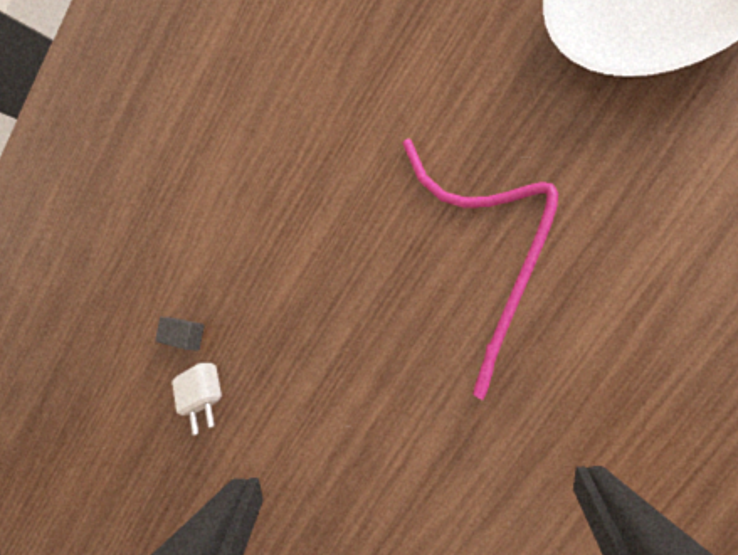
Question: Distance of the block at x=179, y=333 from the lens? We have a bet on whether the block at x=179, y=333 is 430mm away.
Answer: 378mm.

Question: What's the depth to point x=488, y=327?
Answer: 245mm.

